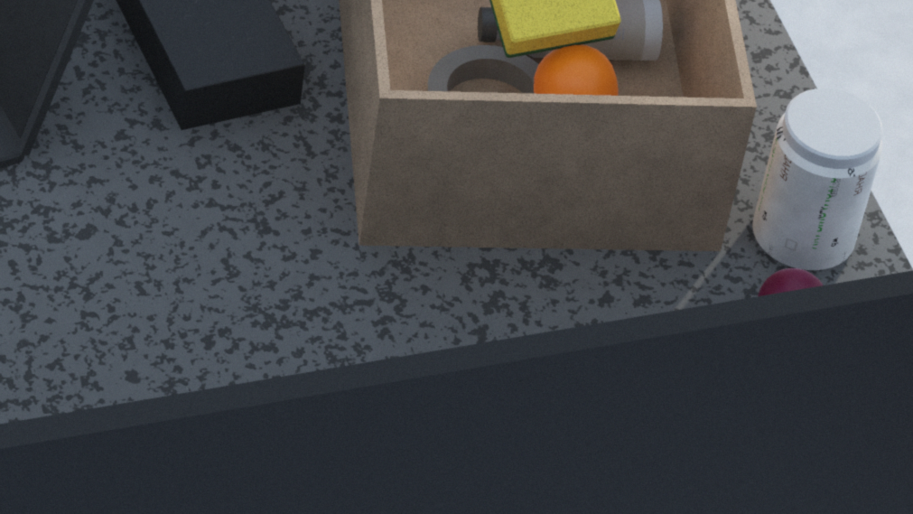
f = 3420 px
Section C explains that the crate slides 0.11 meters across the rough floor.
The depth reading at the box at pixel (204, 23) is 2.9 meters.
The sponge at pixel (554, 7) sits 2.8 meters from the camera.
